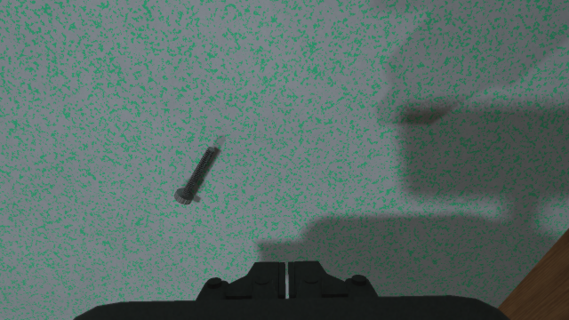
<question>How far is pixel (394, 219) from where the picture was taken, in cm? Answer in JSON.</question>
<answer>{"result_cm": 18.7}</answer>
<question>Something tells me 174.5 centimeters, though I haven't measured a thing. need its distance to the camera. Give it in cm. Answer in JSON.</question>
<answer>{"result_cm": 18.7}</answer>
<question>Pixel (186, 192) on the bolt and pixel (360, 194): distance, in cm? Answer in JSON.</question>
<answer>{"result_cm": 9.2}</answer>
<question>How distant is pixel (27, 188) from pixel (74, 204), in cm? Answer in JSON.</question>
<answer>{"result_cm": 2.5}</answer>
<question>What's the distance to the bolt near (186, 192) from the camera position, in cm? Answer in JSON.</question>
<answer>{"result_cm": 17.2}</answer>
